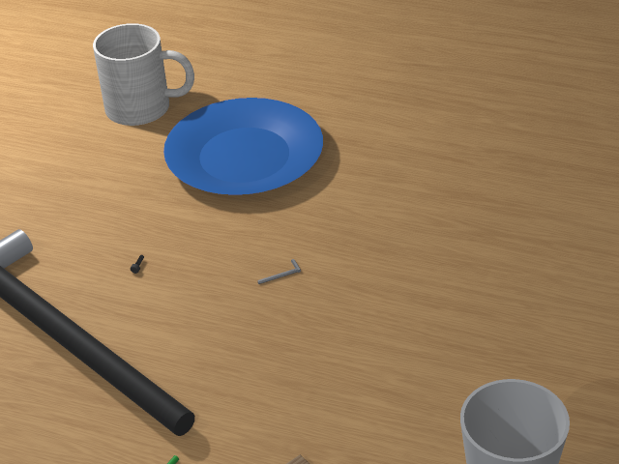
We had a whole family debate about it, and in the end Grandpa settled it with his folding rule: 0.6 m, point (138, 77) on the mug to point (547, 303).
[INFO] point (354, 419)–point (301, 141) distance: 0.5 m
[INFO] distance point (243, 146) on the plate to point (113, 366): 0.4 m
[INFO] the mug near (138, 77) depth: 1.7 m
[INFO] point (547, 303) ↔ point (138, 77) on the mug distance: 0.6 m
